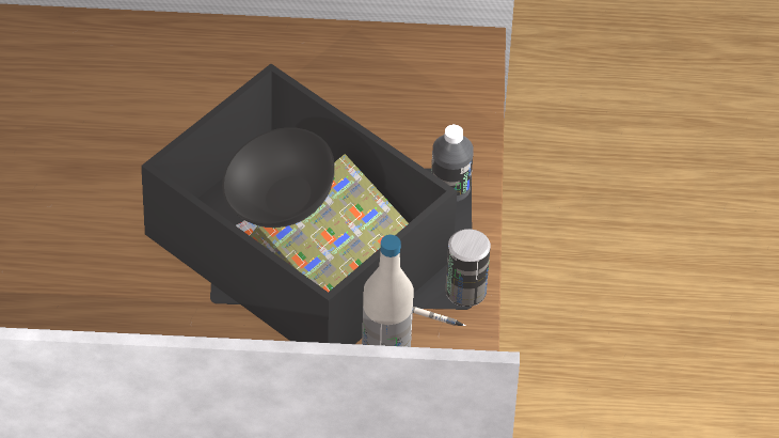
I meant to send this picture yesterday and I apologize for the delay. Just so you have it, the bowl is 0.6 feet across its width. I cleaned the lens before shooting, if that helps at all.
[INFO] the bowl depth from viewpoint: 16.5 feet
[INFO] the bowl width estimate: 0.6 feet
